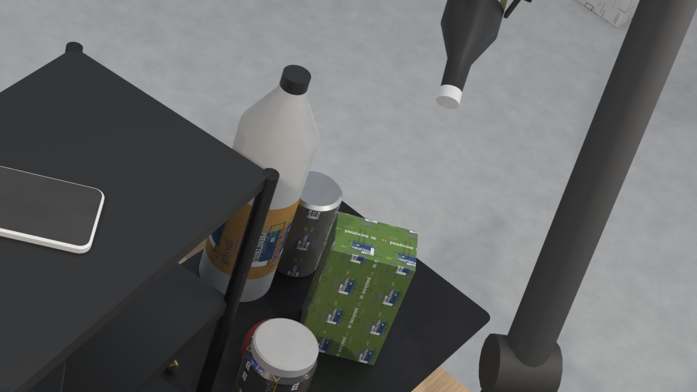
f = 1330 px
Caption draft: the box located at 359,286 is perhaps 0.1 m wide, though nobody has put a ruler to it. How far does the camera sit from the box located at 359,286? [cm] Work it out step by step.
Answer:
Actual size ≈ 10.2 cm
Endpoints: (315, 272), (400, 303)
Apparent size = √((400 - 315)² + (303 - 272)²) = 90 px
Distance = focal length · actual size / apparent size = 1330 · 10.2 / 90 = 150.7 cm
